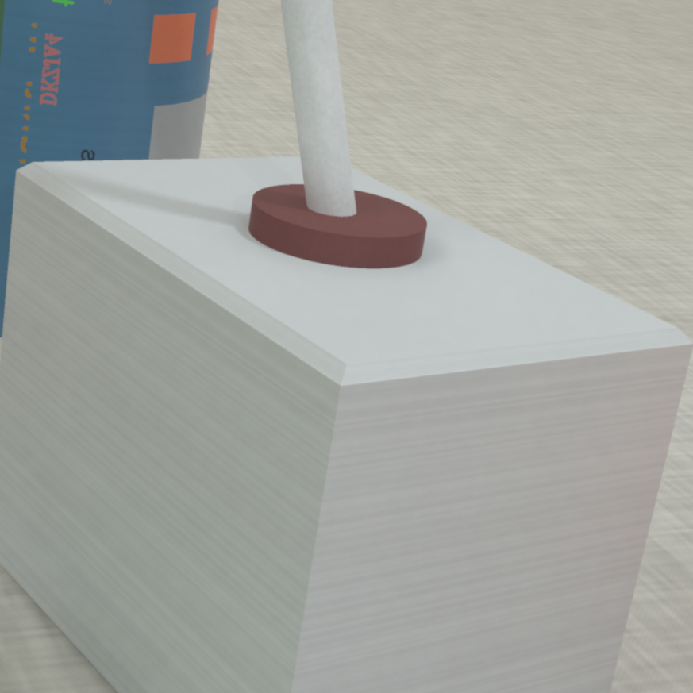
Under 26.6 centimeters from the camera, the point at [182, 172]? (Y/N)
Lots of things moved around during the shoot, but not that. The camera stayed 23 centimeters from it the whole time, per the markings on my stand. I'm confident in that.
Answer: Y
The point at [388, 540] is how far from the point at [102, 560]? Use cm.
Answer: 5 centimeters
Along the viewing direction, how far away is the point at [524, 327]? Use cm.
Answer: 18.9 centimeters
